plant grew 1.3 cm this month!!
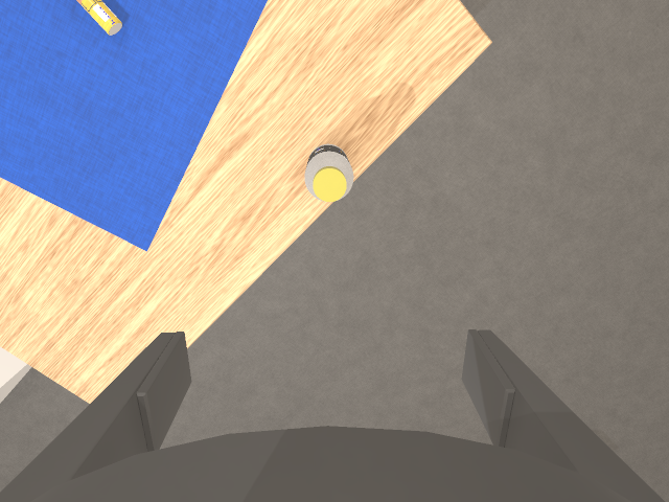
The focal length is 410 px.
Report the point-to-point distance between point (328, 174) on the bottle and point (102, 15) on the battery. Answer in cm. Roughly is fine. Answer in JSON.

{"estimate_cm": 28}

